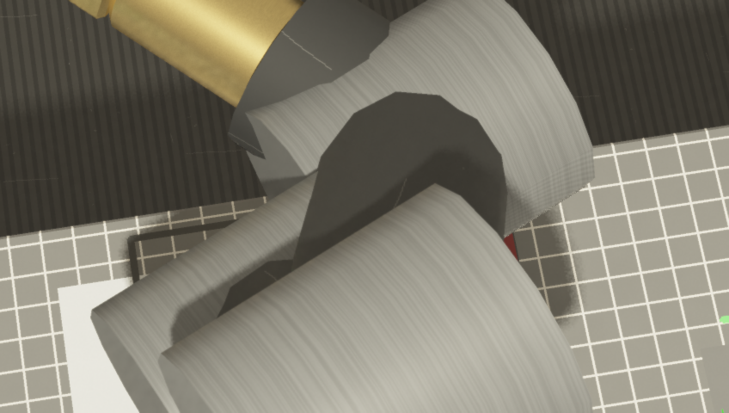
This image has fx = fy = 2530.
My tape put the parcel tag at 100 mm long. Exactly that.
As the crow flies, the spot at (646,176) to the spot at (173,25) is 278 mm.
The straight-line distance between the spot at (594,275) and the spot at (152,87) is 1123 mm.
